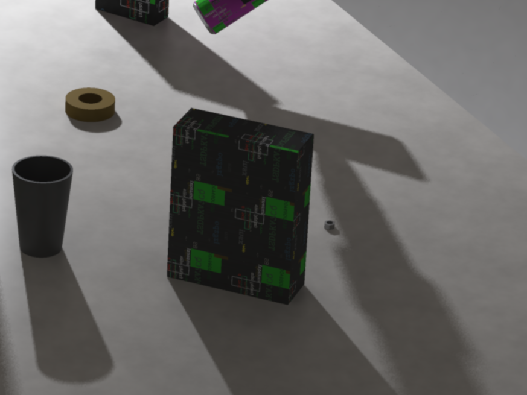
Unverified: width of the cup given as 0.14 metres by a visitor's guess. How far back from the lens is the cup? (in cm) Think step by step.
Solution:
True size ≈ 6.3 cm
Edge pixels: (15, 206), (67, 206)
Size in pixels = 67 − 15 = 52 px
Focal length ≈ 3260 px
Depth = focal length × true size ÷ size in pixels = 3260 × 6.3 ÷ 52 = 395.0 cm
